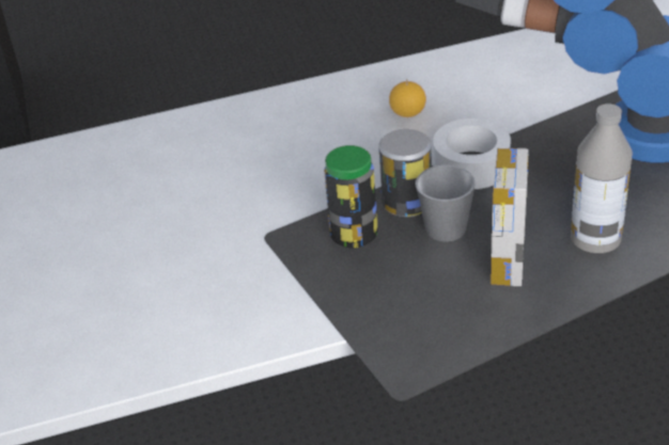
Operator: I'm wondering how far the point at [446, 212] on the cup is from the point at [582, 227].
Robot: 0.18 m.
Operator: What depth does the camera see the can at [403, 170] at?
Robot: 1.53 m.
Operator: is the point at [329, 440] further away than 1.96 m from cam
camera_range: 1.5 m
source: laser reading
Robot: No.
